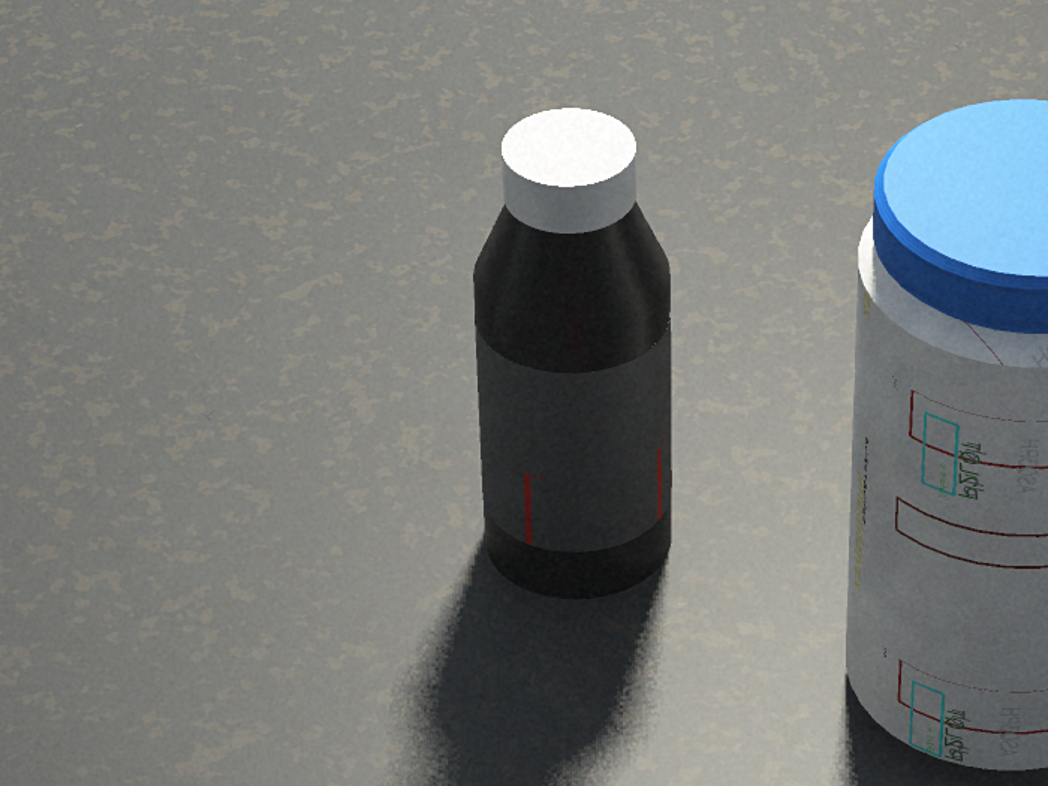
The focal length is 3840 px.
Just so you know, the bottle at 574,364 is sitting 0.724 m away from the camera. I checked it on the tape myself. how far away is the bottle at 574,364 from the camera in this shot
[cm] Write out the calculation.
Depth ~ 72.4 cm (as stated)
So the depth is 72.4 cm.
